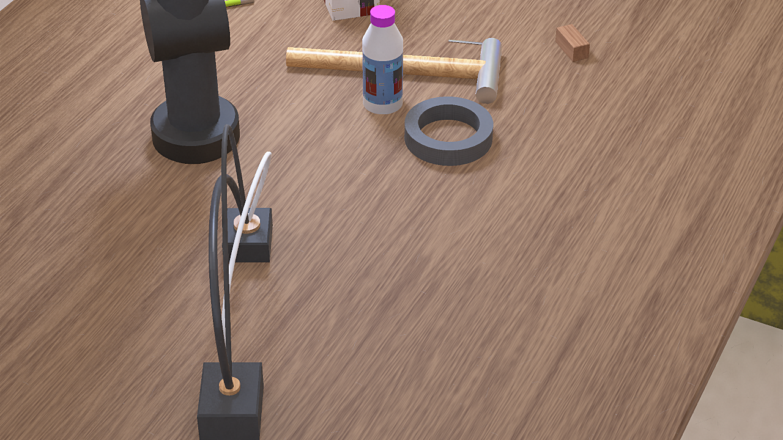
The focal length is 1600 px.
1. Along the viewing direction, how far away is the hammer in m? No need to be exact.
About 2.1 metres.
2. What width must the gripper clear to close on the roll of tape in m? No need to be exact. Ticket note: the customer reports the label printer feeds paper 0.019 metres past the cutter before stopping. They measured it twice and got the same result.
About 0.1 metres.
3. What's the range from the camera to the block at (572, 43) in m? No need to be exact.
About 2.1 metres.
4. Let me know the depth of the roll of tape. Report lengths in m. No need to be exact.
About 1.9 metres.
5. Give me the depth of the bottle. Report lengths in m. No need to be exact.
About 2 metres.
